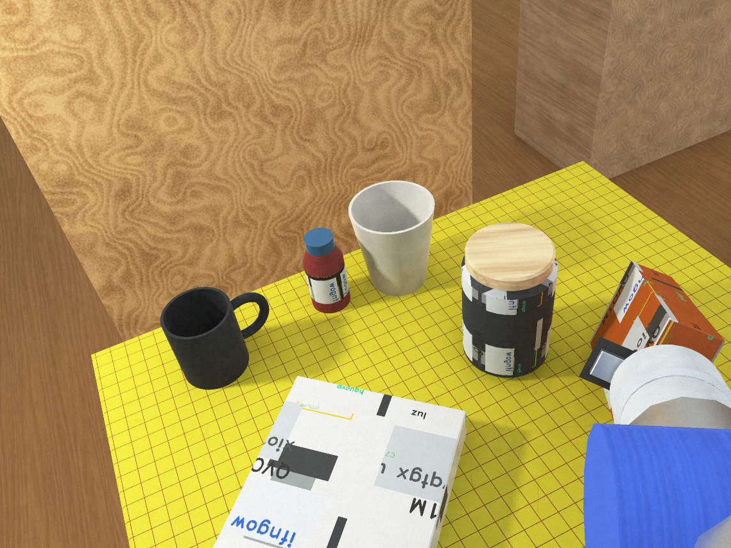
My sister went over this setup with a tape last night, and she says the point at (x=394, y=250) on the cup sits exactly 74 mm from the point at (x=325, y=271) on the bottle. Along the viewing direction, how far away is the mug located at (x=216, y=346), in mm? 638 mm.
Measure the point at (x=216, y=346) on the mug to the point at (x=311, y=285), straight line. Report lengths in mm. 126 mm.
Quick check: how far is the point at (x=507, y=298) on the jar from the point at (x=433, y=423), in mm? 125 mm.
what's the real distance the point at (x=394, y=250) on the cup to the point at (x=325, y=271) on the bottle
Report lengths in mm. 74 mm.
